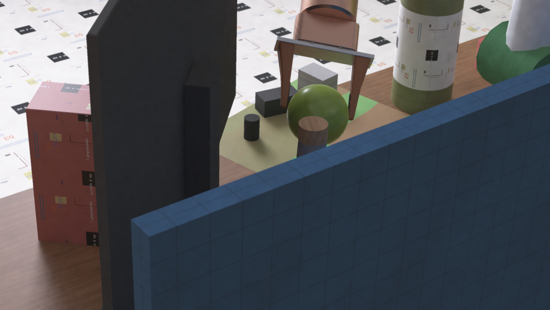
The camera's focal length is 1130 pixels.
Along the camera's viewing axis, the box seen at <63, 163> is 1273 mm out.
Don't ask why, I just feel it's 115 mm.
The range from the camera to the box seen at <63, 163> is 1273 mm.
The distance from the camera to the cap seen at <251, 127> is 1531 mm.
